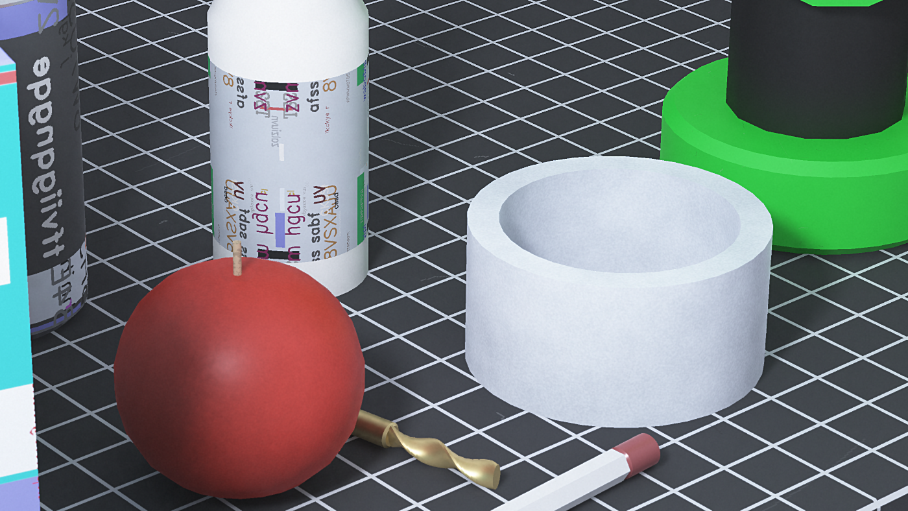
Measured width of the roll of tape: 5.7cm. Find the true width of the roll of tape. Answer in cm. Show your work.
True size = 5.7 cm (from the question)
No estimate is needed, so the answer is 5.7 cm.
